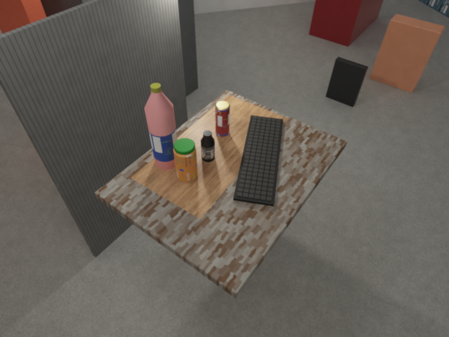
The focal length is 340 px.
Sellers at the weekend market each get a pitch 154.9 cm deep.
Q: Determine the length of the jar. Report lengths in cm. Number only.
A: 14.9
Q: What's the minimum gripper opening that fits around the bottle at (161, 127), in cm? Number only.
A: 8.5
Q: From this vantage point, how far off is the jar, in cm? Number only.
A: 105.9
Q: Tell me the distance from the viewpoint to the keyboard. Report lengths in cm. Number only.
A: 119.2
